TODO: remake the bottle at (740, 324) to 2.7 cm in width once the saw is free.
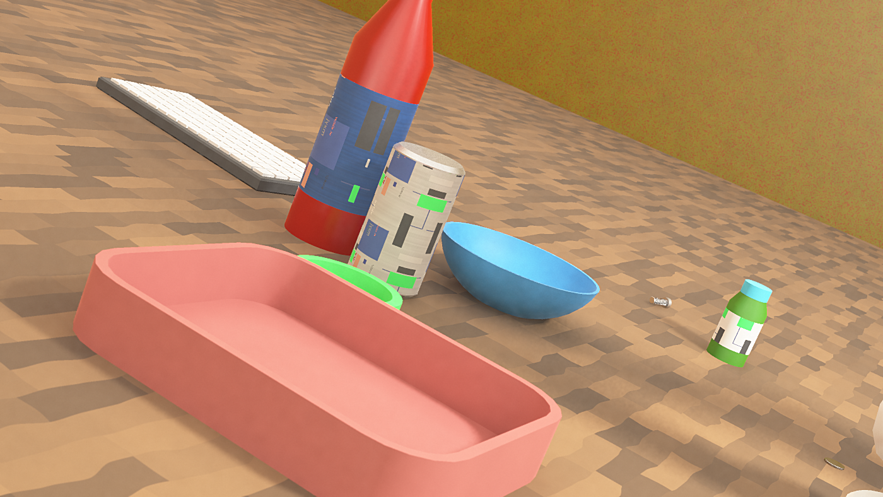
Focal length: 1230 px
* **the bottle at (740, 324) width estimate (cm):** 4.2
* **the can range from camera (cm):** 102.3
